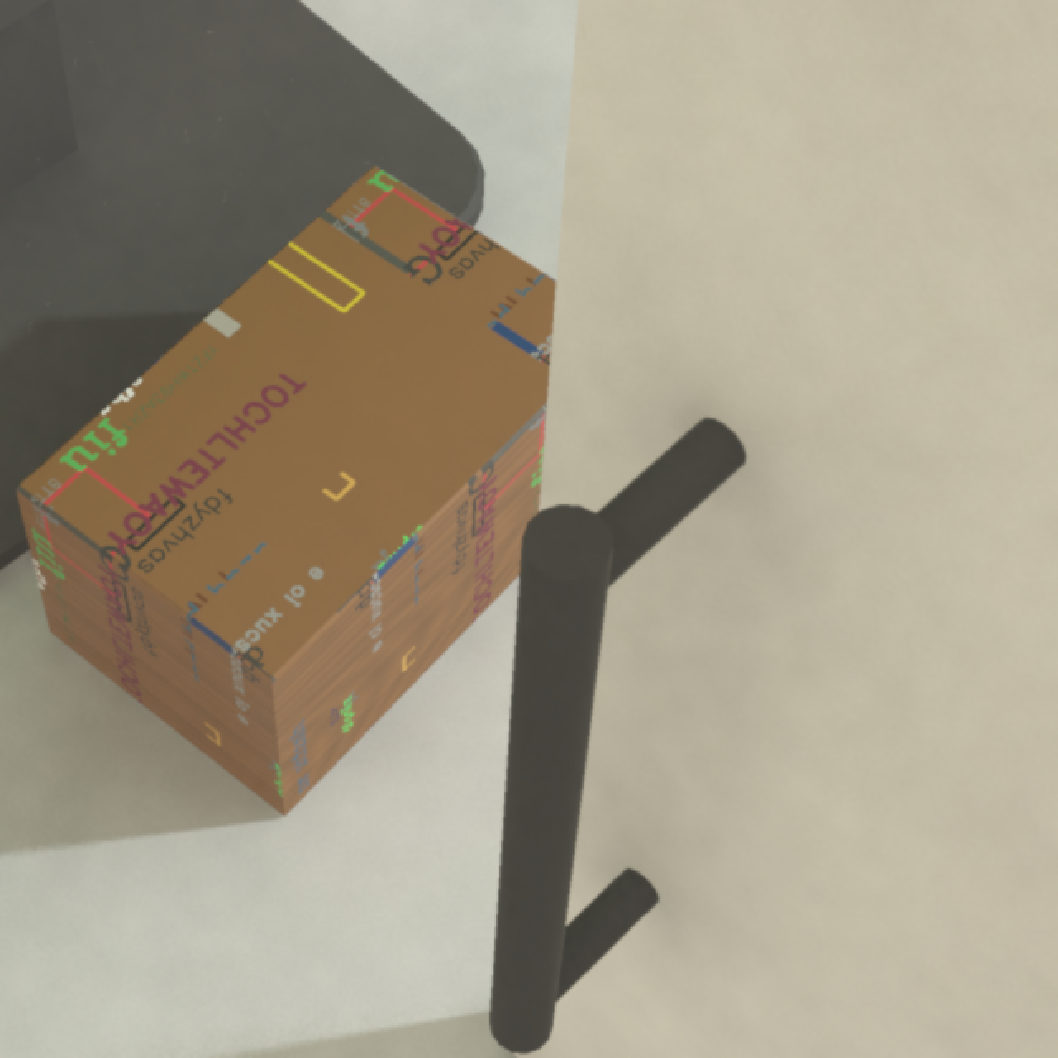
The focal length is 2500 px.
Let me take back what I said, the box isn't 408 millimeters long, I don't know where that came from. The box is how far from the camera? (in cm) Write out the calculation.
Physical size: about 13.9 cm
Edges: (118, 685), (528, 263)
Apparent size = sqrt((528 - 118)^2 + (685 - 263)^2) = 588 px
Distance from the camera = focal length * physical size / apparent size = 2500 * 13.9 / 588 = 59.1 cm
